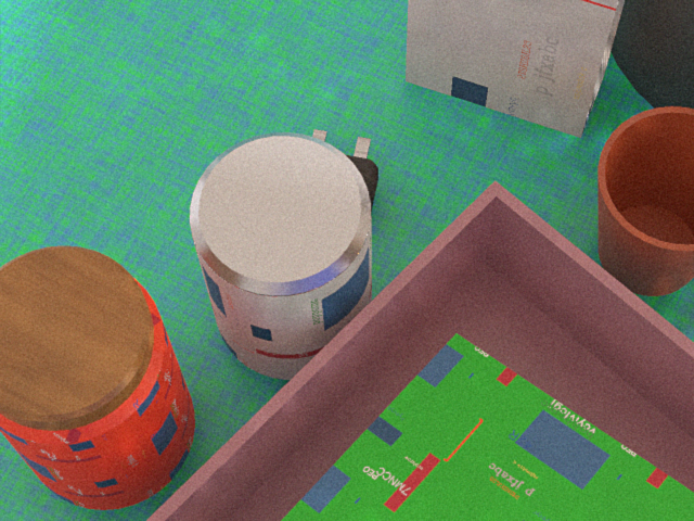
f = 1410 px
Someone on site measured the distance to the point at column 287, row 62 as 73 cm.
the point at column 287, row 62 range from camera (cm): 73
